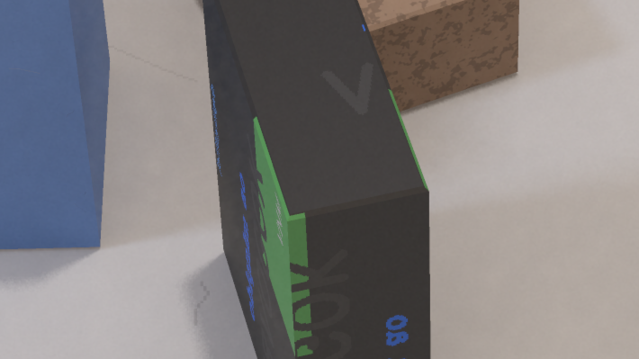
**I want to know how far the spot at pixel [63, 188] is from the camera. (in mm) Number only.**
651

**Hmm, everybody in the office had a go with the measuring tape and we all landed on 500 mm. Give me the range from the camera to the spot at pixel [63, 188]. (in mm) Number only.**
500

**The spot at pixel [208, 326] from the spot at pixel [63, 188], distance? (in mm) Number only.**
31

